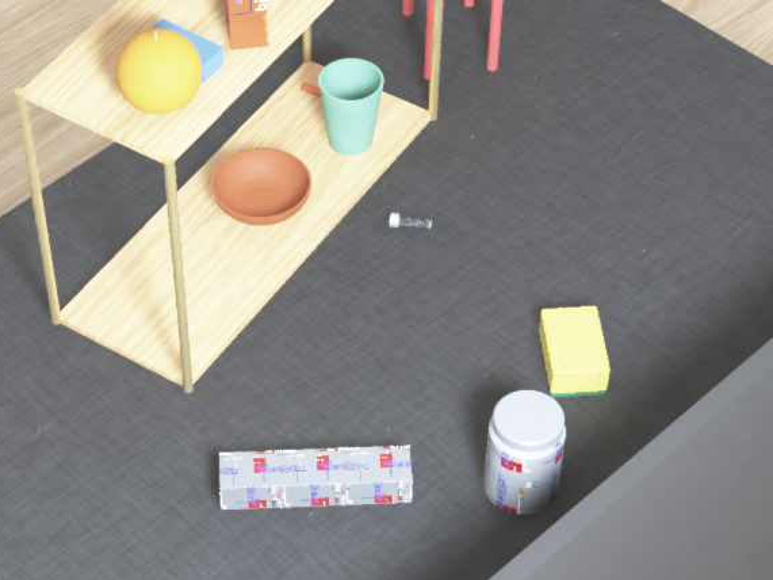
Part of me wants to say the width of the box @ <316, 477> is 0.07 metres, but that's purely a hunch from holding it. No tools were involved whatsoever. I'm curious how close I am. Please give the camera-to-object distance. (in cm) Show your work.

Physical span ≈ 5.6 cm
Edge pixels: (314, 448), (316, 505)
Span in pixels = sqrt((316 - 314)^2 + (505 - 448)^2) = 57 px
Focal length ≈ 2030 px
Distance from the camera = focal length * physical span / span in pixels = 2030 * 5.6 / 57 = 199.4 cm
